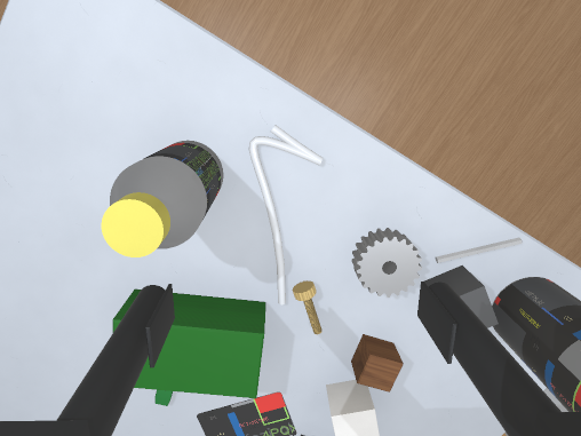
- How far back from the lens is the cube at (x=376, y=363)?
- Around 33.5 cm.
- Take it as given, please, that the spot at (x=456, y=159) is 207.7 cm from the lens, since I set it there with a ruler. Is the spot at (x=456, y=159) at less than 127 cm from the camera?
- No.
